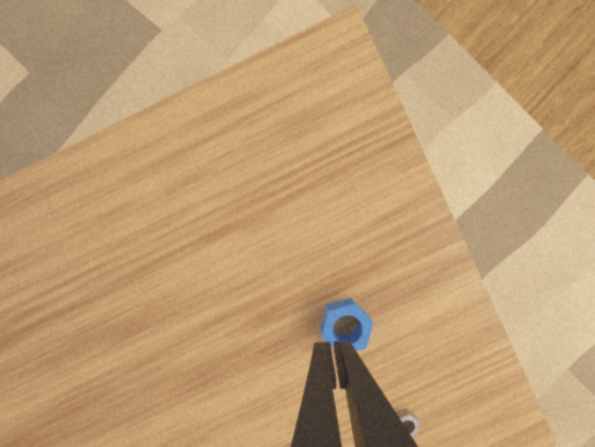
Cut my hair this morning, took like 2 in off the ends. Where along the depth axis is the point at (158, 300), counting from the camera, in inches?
Roughly 8.1 in from the viewpoint.
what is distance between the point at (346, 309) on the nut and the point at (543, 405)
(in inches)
Roughly 5.4 in.
